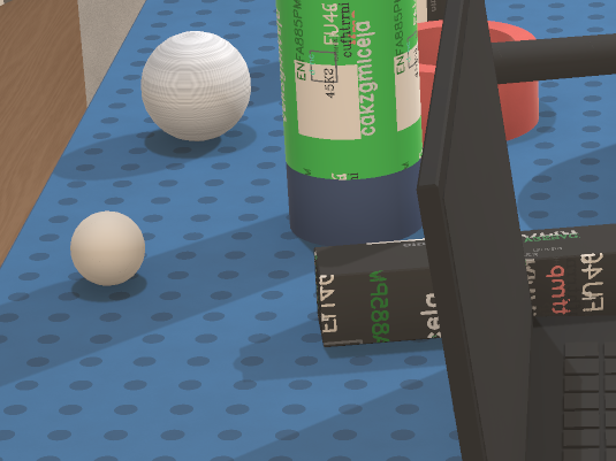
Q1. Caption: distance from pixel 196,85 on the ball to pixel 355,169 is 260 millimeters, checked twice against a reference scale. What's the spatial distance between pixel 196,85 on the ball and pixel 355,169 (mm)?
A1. 260

